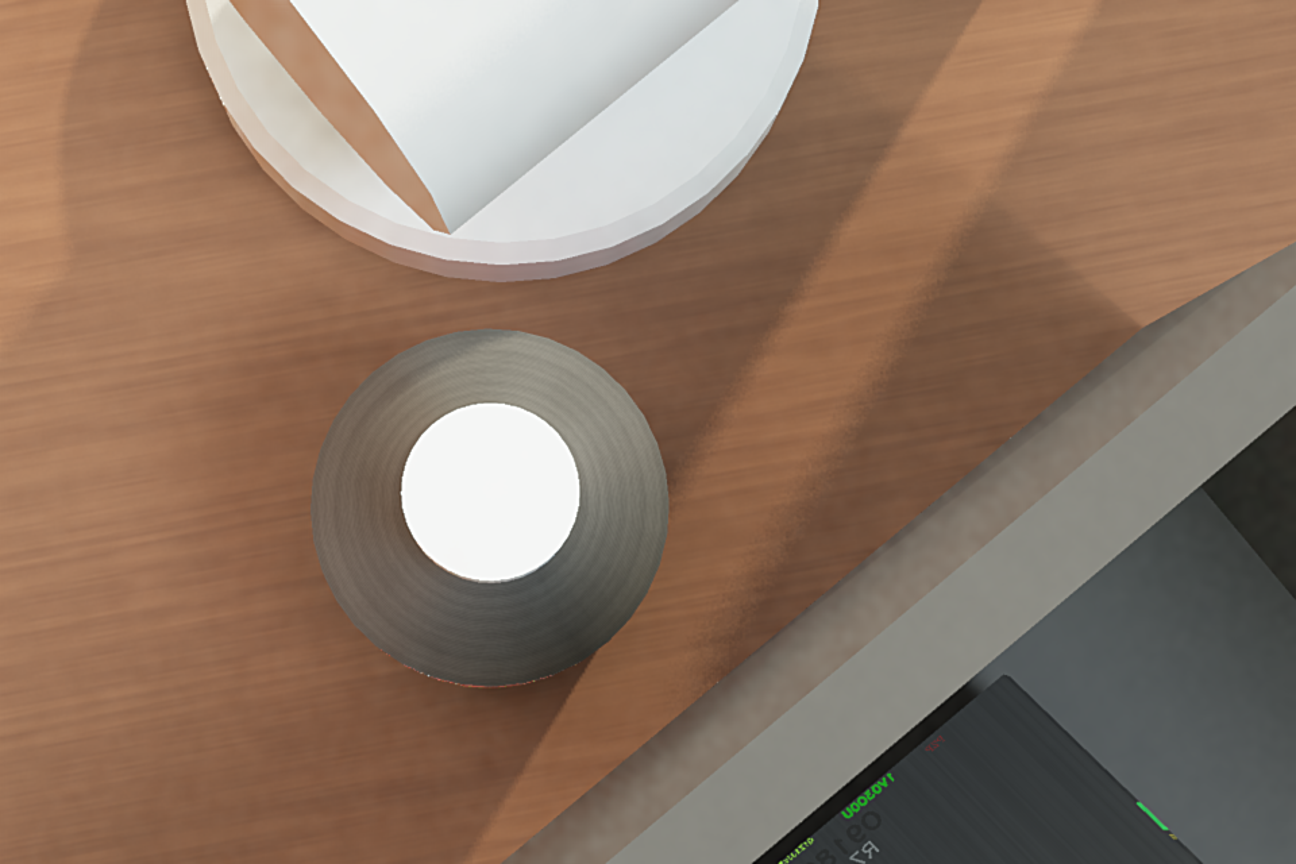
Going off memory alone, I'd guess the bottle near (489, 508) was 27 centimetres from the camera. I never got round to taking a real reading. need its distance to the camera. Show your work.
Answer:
Actual size ≈ 6.5 cm
Opposite edges: (343, 407), (636, 608)
Size in pixels = √((636 - 343)² + (608 - 407)²) = 355 px
Focal length ≈ 3140 px
Depth = focal length × actual size / size in pixels = 3140 × 6.5 / 355 = 57.5 cm
